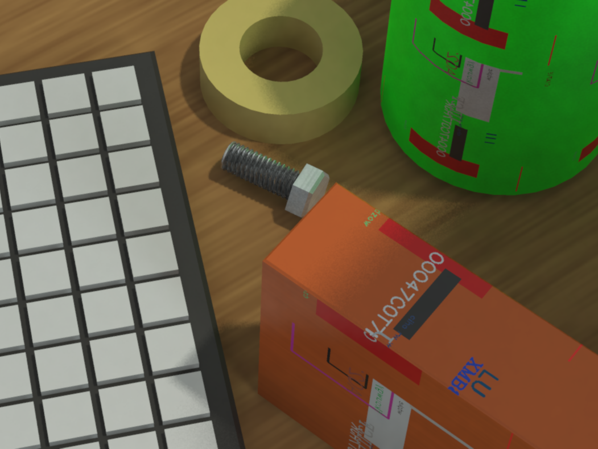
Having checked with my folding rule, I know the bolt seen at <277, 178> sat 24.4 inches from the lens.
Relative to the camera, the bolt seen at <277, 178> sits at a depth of 24.4 inches.
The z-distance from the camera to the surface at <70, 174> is 24.1 inches.
